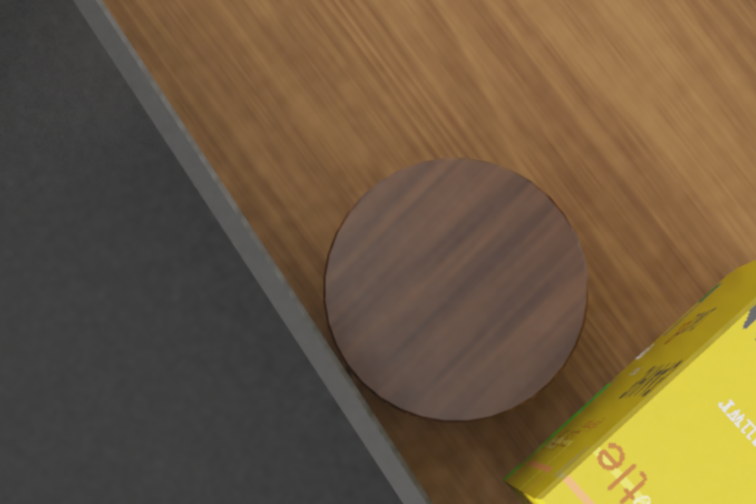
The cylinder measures 50 mm across.
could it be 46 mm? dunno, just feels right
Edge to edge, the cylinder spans 50 mm.
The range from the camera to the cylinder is 350 mm.
